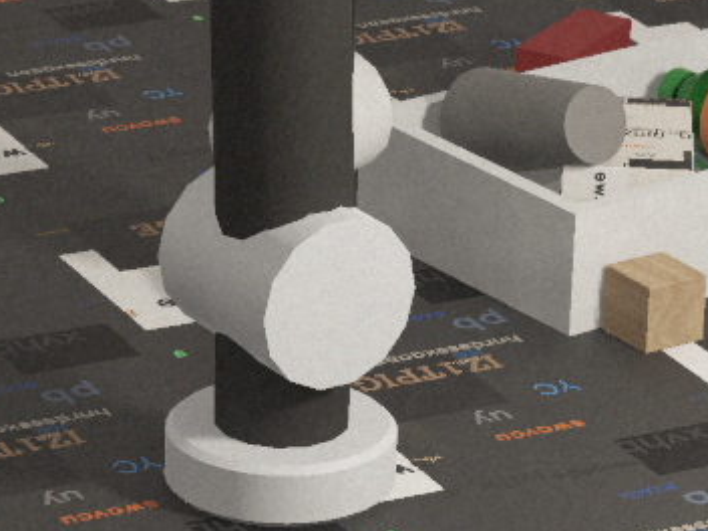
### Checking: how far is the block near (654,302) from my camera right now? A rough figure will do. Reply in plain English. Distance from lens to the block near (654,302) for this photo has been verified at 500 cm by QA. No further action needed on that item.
Depth: 500 cm.

